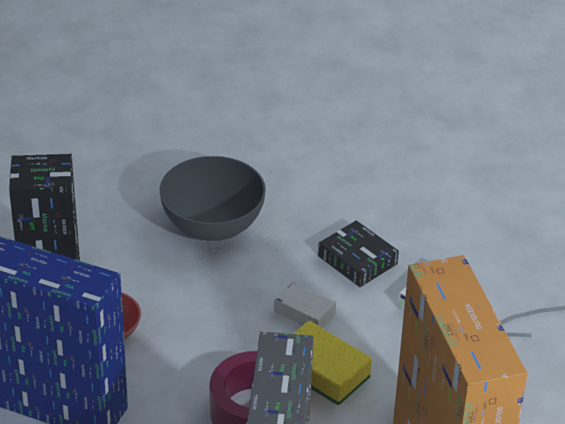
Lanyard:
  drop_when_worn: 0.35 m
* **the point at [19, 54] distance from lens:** 2.55 m
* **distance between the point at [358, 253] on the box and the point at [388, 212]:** 0.13 m
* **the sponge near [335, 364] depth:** 2.02 m
